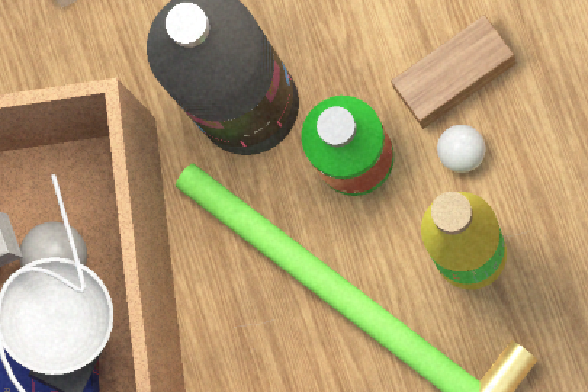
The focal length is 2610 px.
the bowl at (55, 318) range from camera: 2.1 m
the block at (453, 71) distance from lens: 2.2 m
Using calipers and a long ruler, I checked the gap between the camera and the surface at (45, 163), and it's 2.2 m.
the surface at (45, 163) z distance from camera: 2.2 m
